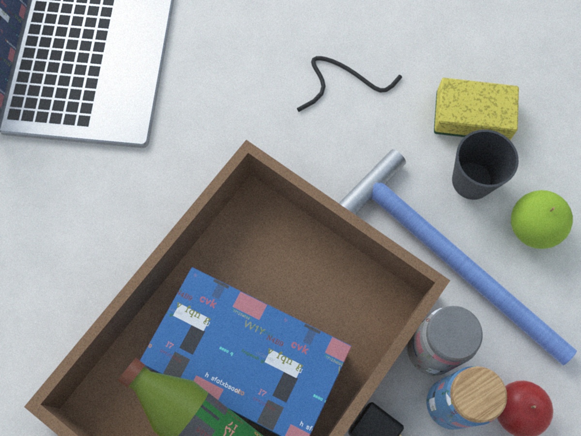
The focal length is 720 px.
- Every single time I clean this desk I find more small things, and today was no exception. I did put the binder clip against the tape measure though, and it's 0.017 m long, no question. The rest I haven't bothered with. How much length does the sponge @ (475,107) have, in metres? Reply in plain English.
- 0.107 m end to end.
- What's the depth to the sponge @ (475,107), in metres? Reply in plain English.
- Looks like 0.953 m.
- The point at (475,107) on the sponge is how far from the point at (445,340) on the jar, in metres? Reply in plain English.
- Roughly 0.343 m in a straight line.
